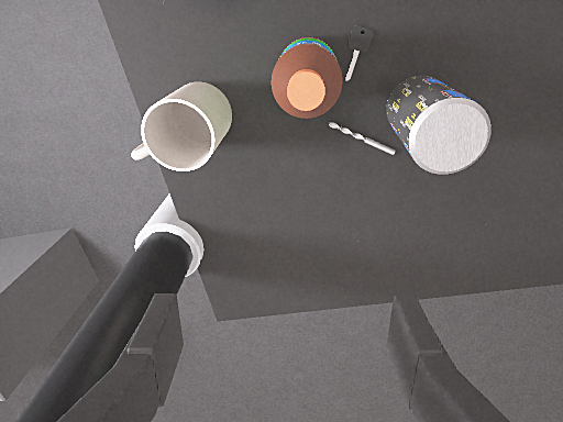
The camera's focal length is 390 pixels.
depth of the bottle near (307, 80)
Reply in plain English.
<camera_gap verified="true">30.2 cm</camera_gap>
The depth of the bottle near (307, 80) is 30.2 cm.
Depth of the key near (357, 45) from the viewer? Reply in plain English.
In camera coordinates, the key near (357, 45) has a depth of 40.1 cm.
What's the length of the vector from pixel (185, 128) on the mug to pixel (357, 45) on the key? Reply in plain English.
The distance from pixel (185, 128) on the mug to pixel (357, 45) on the key is 21.2 cm.
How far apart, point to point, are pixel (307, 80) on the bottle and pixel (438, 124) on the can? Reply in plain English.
Pixel (307, 80) on the bottle and pixel (438, 124) on the can are 11.3 cm apart.
